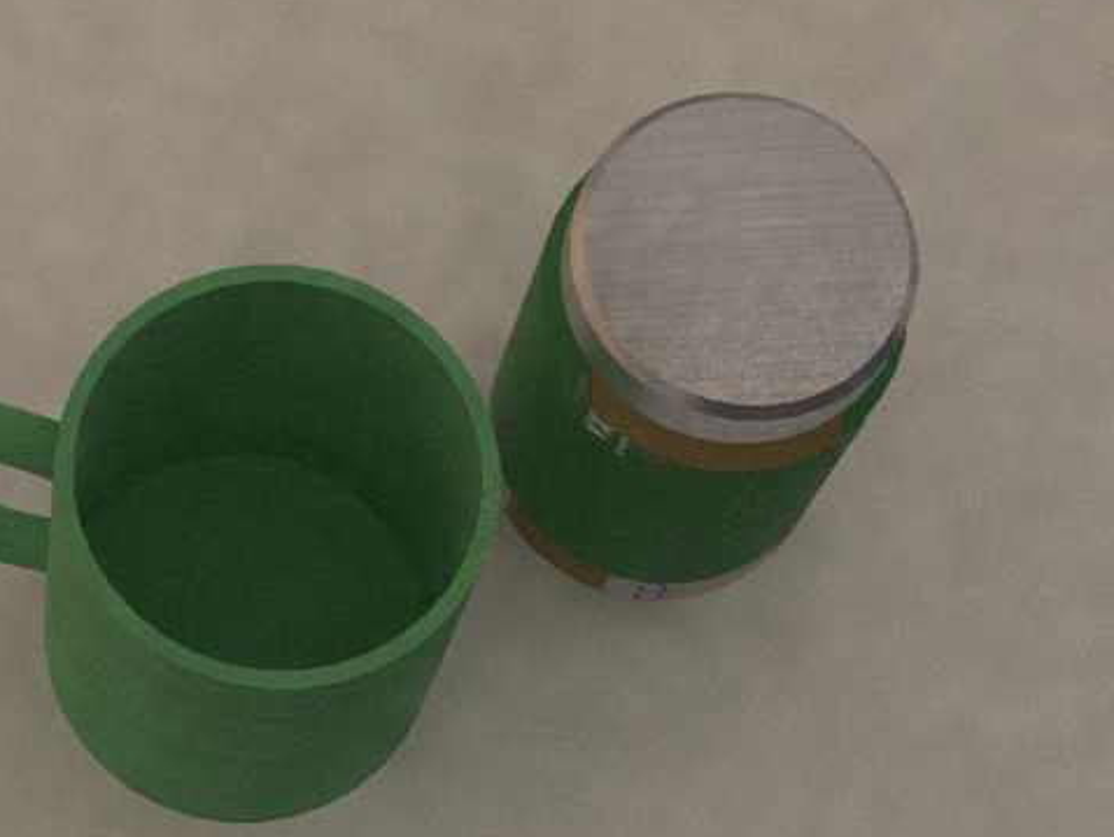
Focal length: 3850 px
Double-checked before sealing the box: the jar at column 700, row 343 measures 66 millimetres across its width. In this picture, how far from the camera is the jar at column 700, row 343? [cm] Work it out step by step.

Real size ≈ 6.6 cm (from the question)
Edge pixels: (532, 282), (869, 412)
Size in pixels = √((869 − 532)² + (412 − 282)²) = 361 px
Depth = focal length × real size ÷ size in pixels = 3850 × 6.6 ÷ 361 = 70.4 cm
